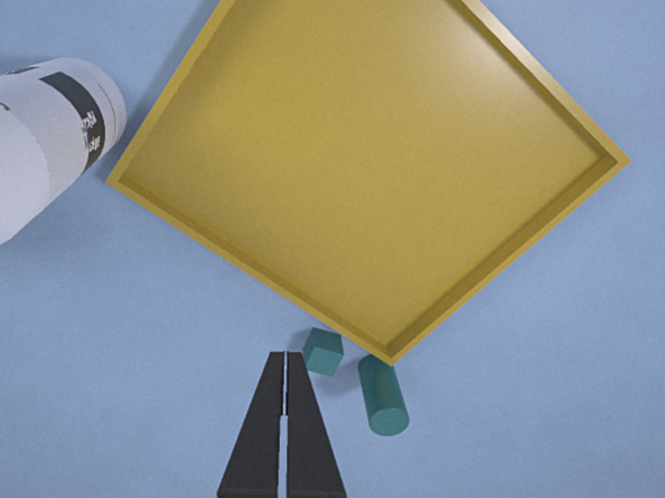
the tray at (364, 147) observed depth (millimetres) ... 286
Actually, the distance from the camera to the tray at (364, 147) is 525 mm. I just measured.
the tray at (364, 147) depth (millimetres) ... 525
